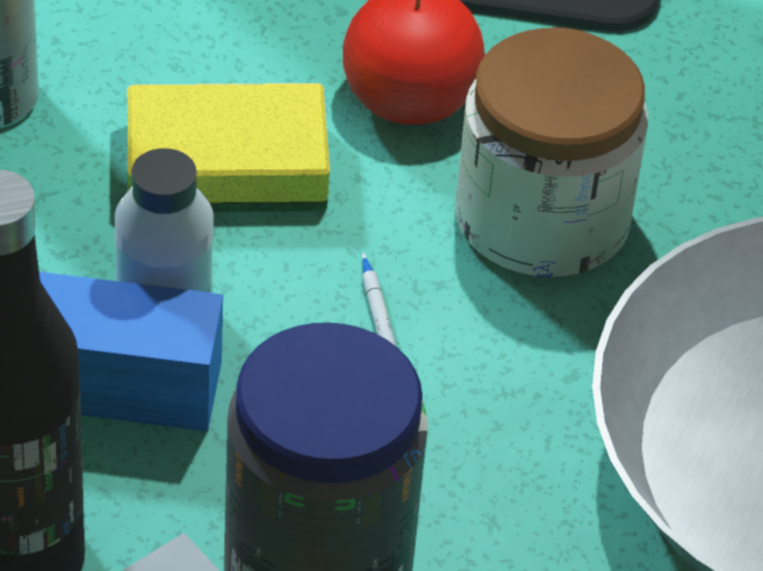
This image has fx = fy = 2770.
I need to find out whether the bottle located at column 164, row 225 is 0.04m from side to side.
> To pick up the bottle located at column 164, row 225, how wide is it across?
0.05m
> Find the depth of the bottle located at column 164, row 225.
1.27m
